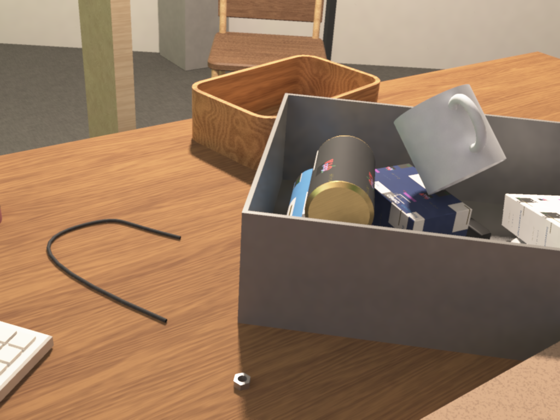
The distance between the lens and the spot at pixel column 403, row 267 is 0.588 m.
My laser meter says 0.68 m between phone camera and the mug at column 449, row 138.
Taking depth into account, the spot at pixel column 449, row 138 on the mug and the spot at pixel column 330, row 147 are 0.122 m apart.
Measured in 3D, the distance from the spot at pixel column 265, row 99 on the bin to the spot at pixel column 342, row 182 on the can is 0.499 m.
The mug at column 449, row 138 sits 0.68 m from the camera.
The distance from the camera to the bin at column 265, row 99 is 1.104 m.
